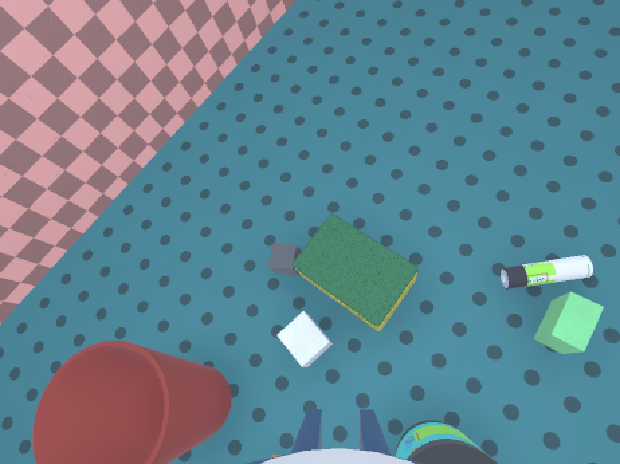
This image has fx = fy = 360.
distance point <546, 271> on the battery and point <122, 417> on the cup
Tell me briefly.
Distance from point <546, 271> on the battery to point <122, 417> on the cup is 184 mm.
Using the given value, 184 mm.
